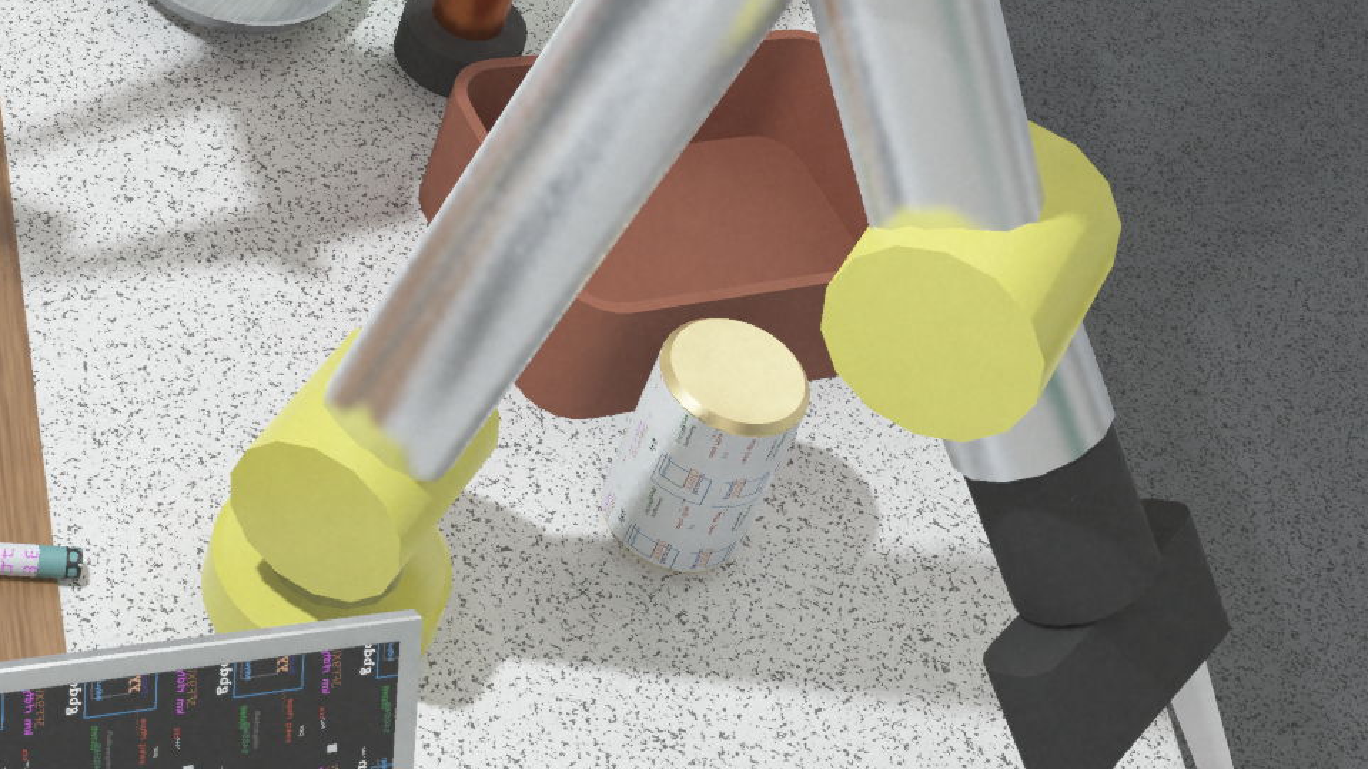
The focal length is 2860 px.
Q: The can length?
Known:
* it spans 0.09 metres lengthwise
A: 0.09 metres.
